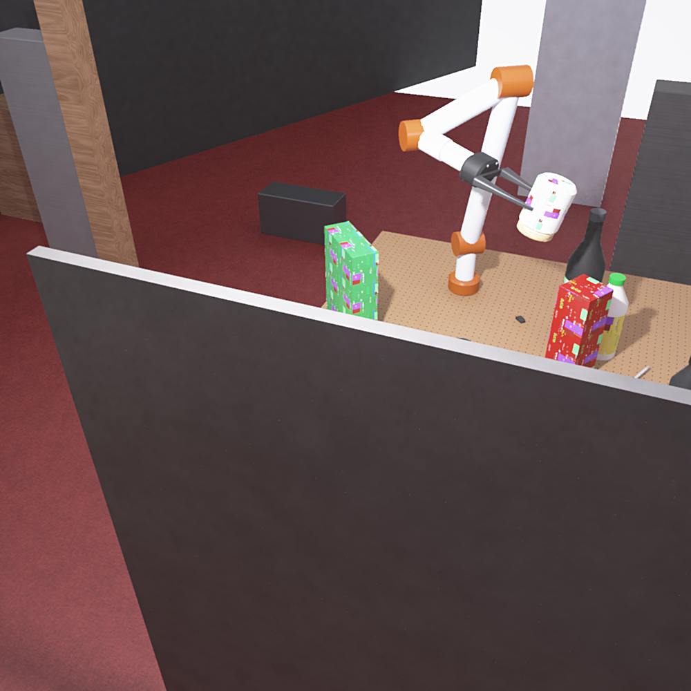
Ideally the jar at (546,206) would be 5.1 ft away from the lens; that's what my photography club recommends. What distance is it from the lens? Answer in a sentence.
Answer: The distance between the lens and the jar at (546,206) is 4 ft.
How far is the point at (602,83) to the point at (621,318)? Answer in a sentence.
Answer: Between the point at (602,83) and the point at (621,318), the distance is 8.5 ft.
